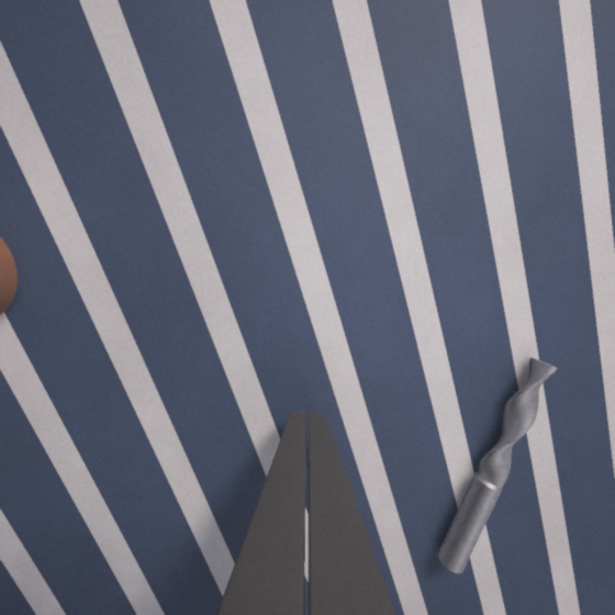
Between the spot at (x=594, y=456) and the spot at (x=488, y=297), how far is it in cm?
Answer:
7 cm
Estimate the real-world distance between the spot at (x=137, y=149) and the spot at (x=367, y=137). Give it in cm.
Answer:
6 cm
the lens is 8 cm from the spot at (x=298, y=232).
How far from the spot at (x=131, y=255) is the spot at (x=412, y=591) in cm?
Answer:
13 cm
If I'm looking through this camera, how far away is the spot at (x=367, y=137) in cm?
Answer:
8 cm
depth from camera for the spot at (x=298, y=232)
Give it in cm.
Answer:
8 cm
